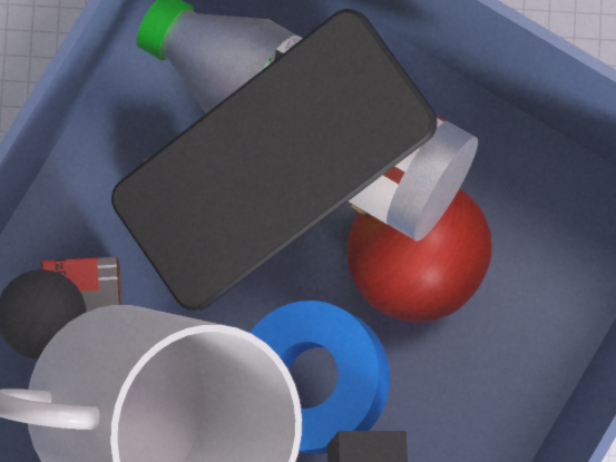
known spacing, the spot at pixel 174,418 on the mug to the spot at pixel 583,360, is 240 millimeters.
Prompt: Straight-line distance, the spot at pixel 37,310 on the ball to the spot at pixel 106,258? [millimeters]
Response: around 58 millimeters

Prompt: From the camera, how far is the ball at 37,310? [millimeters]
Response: around 1139 millimeters

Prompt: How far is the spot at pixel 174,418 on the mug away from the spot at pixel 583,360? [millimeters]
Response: 240 millimeters

